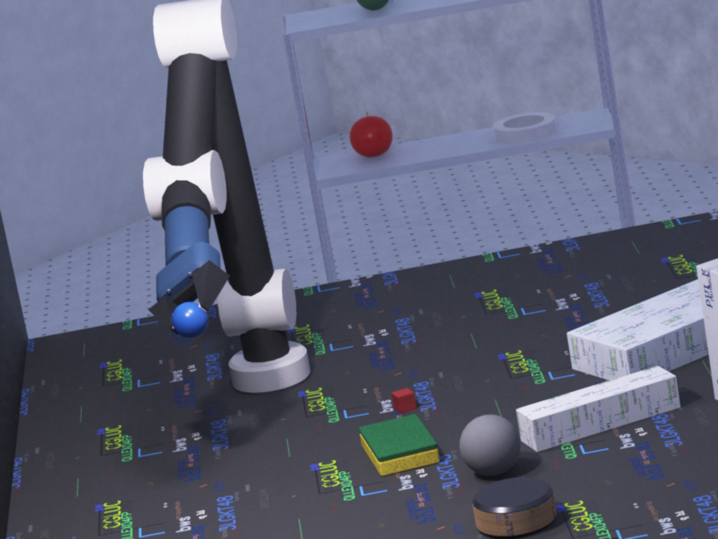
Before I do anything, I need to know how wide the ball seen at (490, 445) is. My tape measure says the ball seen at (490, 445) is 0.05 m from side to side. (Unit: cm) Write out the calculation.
Physical size ≈ 5.0 cm (as stated)
No estimate is needed, so the answer is 5.0 cm.
